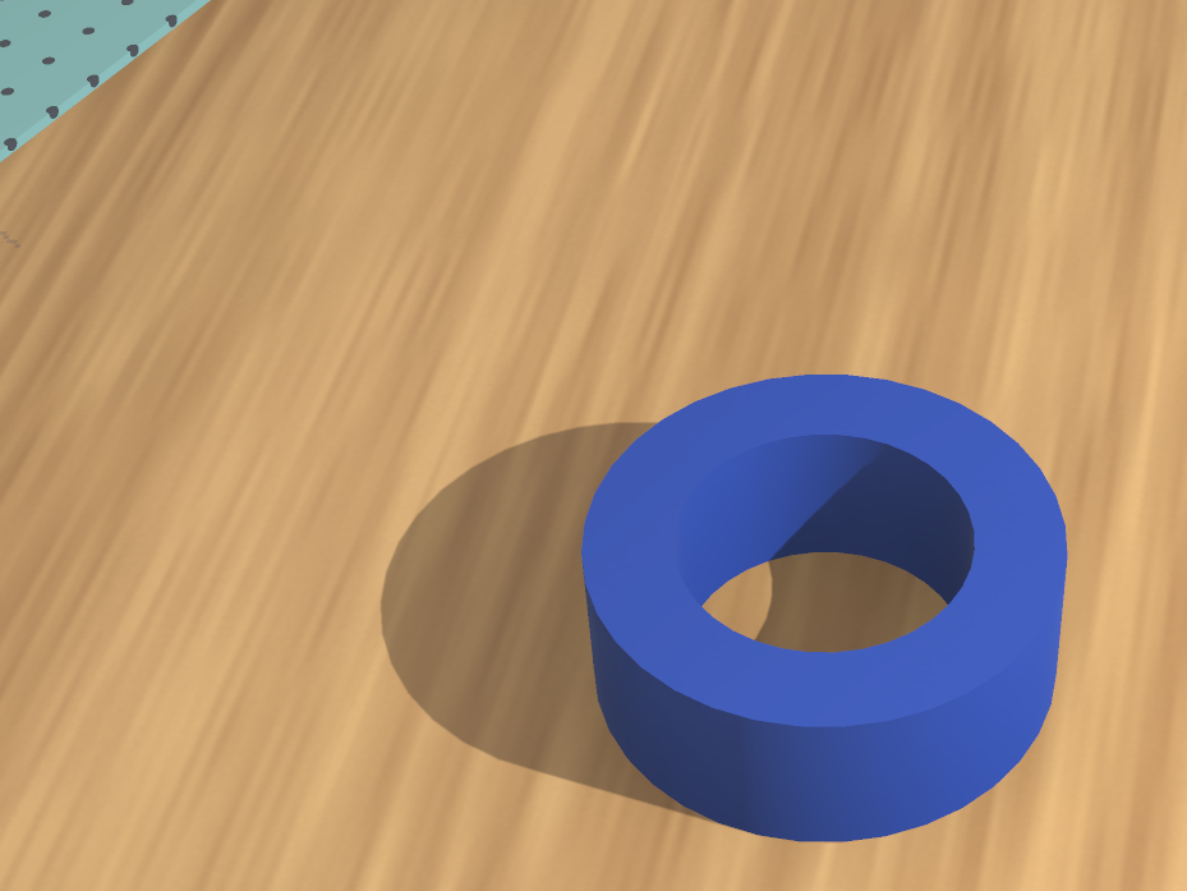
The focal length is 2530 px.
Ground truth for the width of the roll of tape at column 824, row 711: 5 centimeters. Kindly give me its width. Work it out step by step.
Real size ≈ 5.0 cm (as stated)
There's nothing to calculate: the width is 5.0 cm.
